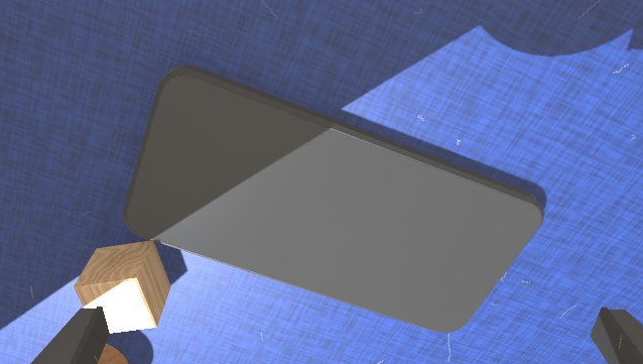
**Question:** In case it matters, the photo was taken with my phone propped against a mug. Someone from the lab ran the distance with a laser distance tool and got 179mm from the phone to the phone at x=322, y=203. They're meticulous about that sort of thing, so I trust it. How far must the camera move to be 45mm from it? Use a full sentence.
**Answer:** Going by the figure you gave, it's 134mm.

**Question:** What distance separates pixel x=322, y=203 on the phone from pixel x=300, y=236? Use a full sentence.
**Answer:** The straight-line distance between pixel x=322, y=203 on the phone and pixel x=300, y=236 is 16mm.

